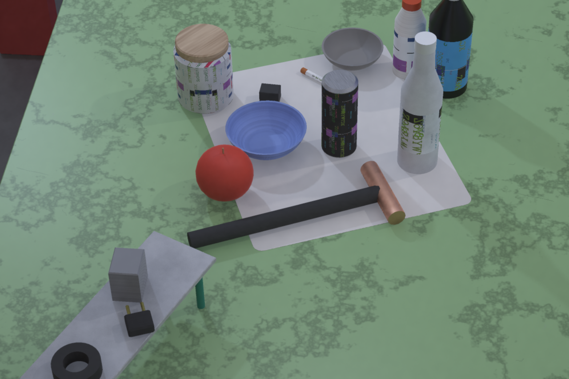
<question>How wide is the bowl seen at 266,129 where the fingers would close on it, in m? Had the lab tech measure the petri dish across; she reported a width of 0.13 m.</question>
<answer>0.12 m</answer>
